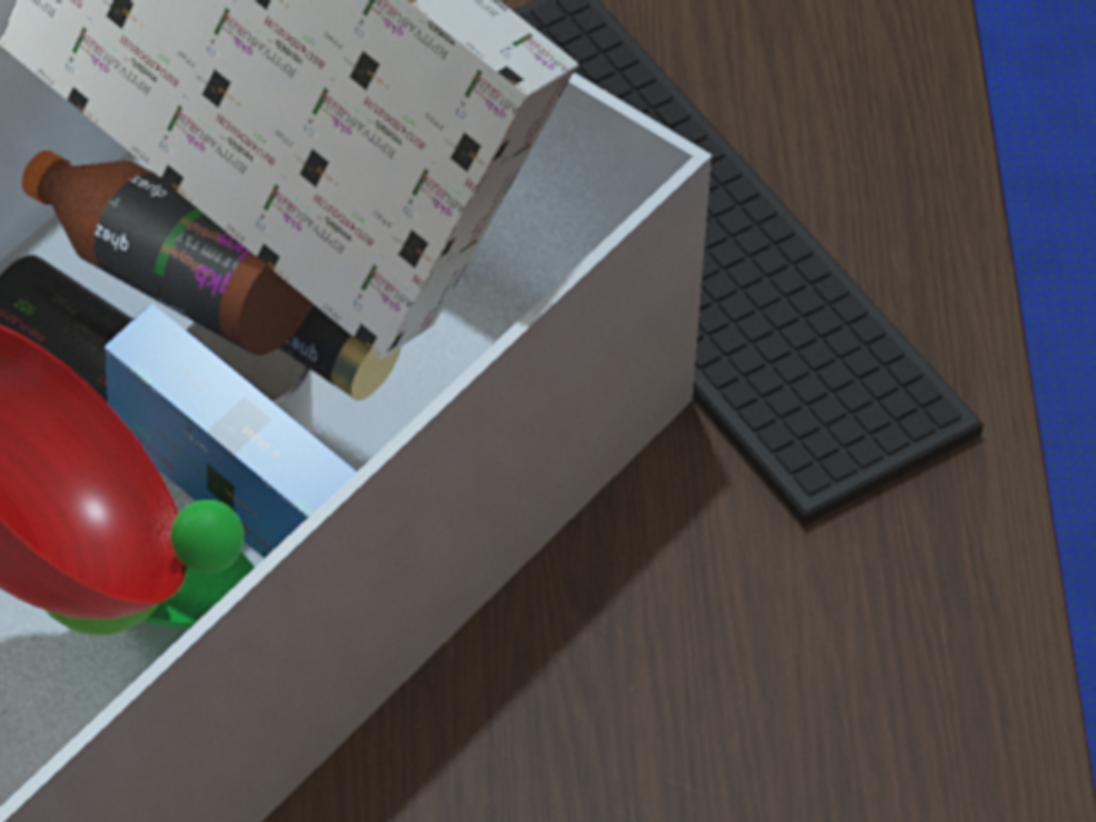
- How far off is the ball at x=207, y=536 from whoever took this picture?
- The ball at x=207, y=536 has a depth from the camera of 8.2 feet.
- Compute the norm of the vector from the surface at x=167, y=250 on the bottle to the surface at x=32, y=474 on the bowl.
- The 3D distance between the surface at x=167, y=250 on the bottle and the surface at x=32, y=474 on the bowl comes to 0.5 feet.
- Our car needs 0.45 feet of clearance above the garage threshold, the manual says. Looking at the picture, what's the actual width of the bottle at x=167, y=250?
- The bottle at x=167, y=250 measures 0.2 feet across.
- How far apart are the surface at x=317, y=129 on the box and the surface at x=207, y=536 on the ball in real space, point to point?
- The distance from the surface at x=317, y=129 on the box to the surface at x=207, y=536 on the ball is 0.8 feet.
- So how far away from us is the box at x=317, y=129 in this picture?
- Seen from the camera, the box at x=317, y=129 lies at a depth of 8.4 feet.
